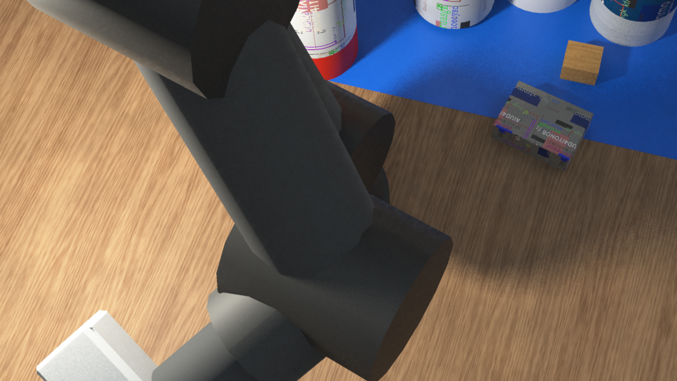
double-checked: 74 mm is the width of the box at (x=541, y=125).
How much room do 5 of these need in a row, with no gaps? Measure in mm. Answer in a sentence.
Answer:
That comes to 370 mm.
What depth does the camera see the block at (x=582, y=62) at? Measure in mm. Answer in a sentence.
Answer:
The depth of the block at (x=582, y=62) is 898 mm.
